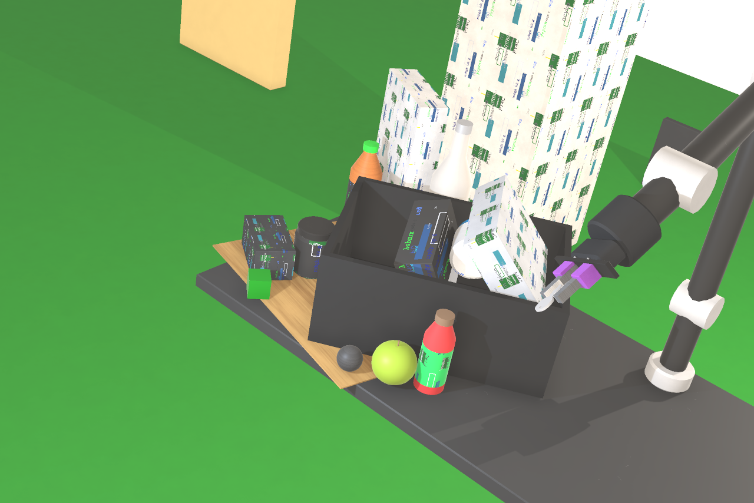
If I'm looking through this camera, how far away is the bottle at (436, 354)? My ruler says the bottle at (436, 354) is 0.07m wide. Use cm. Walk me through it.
True size ≈ 7.0 cm, as given
Edge pixels: (421, 347), (452, 355)
Size in the image = √((452 − 421)² + (355 − 347)²) = 32 px
Focal length ≈ 970 px
Distance = focal length × true size ÷ size in the image = 970 × 7.0 ÷ 32 = 212.2 cm
